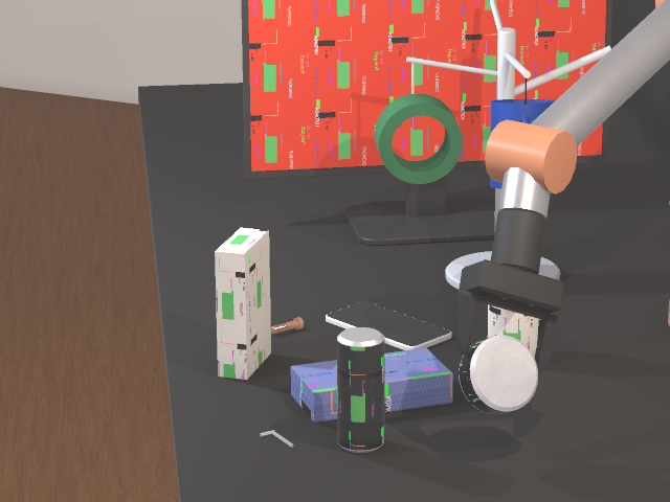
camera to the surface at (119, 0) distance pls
~6.93 metres.
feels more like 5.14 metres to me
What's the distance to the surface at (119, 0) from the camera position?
~6.93 metres.
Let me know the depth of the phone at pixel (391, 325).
~3.07 metres.
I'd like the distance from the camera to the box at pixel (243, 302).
~2.89 metres.
